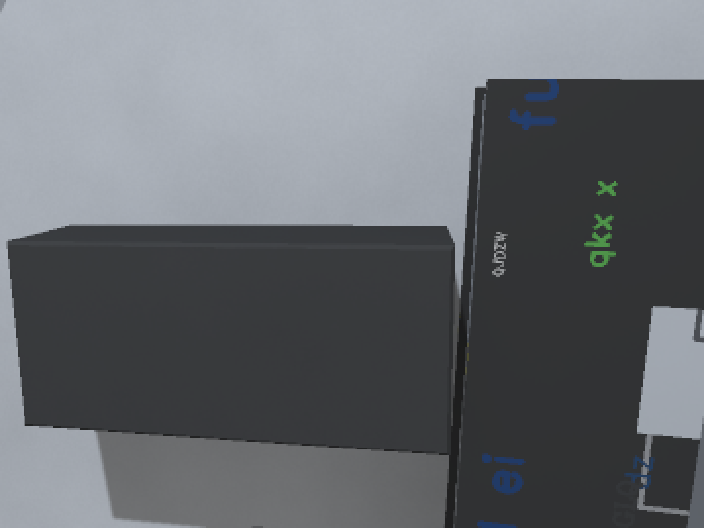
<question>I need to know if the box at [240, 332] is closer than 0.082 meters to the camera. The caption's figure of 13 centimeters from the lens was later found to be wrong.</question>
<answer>No</answer>
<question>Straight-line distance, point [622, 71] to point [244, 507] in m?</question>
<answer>0.139 meters</answer>
